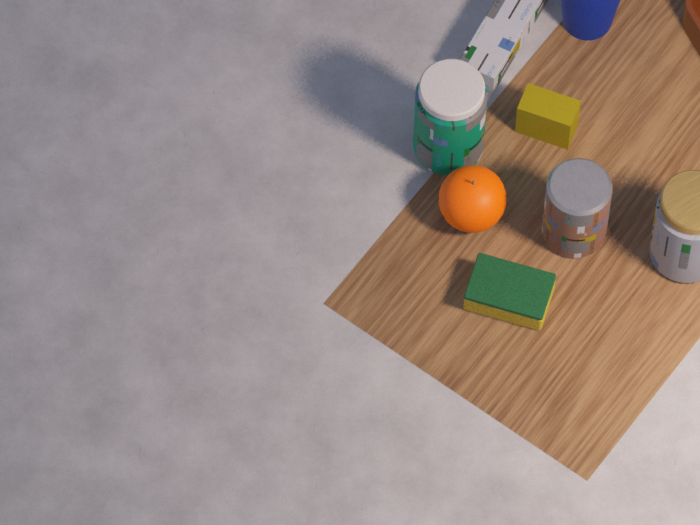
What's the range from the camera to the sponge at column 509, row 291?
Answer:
It's roughly 4.15 m from the lens.
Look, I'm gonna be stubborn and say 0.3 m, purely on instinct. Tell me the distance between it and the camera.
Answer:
Maybe 4.15 m.
